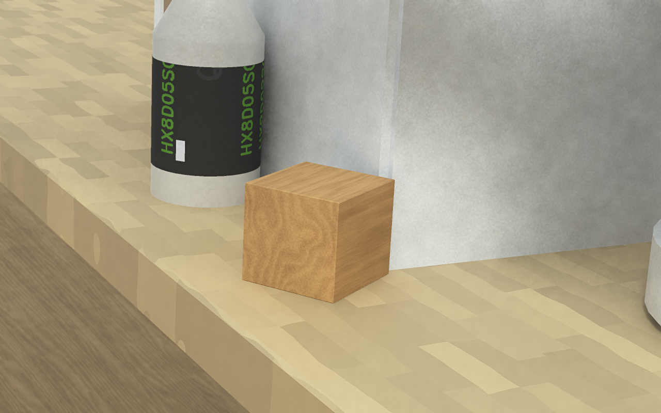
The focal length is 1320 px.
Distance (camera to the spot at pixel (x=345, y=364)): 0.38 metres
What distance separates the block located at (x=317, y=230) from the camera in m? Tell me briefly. The depth is 0.424 metres.
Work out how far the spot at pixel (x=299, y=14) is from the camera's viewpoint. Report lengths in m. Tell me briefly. 0.502 metres.
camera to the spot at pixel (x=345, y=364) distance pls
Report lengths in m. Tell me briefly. That's 0.38 metres.
